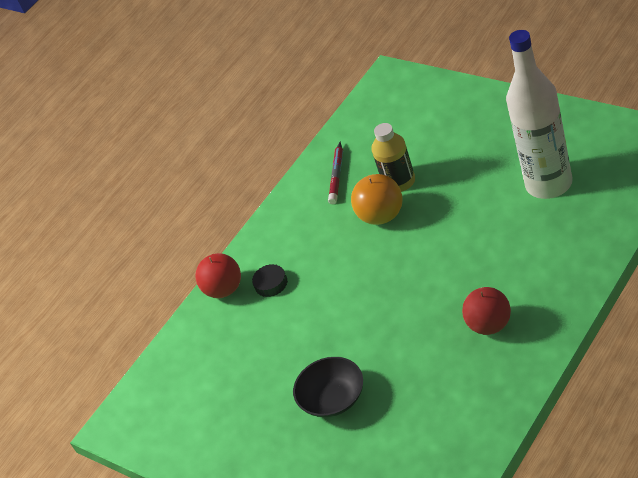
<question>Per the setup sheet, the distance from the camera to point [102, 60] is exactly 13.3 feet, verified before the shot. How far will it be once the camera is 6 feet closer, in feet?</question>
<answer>It works out to 7.3 feet.</answer>
